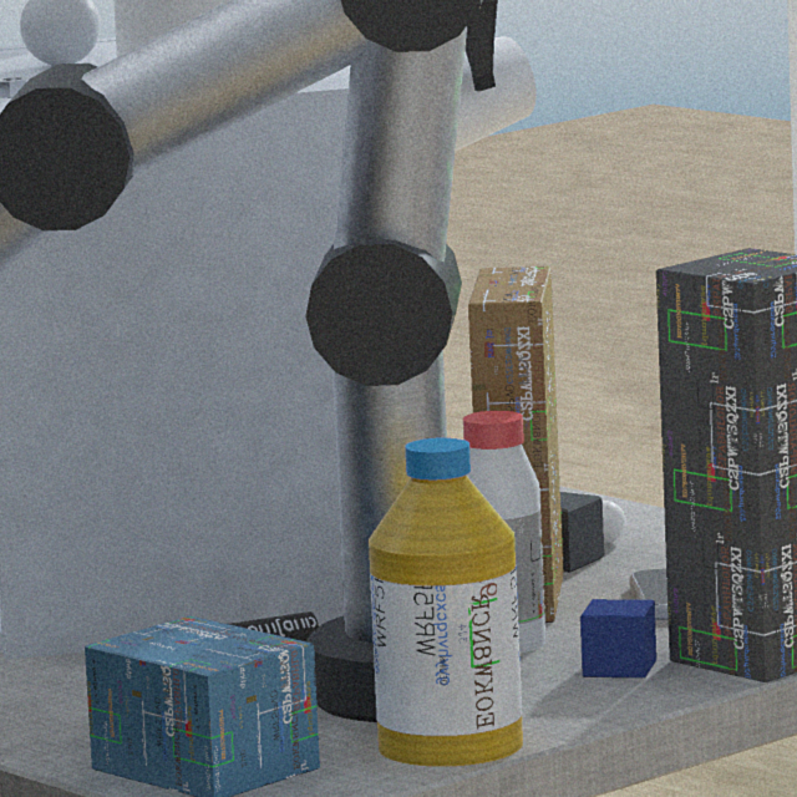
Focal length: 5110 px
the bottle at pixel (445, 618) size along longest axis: 0.15 metres
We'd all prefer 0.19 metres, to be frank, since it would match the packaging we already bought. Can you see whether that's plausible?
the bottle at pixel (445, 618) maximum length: 0.15 metres
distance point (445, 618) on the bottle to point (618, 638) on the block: 0.17 metres
